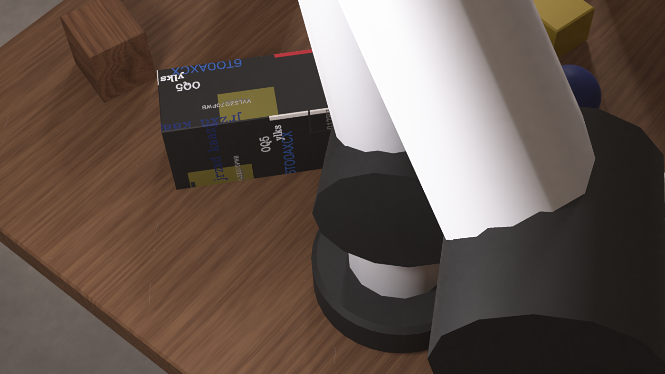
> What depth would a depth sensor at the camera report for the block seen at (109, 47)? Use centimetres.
81.9
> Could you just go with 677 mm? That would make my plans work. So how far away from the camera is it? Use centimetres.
81.9
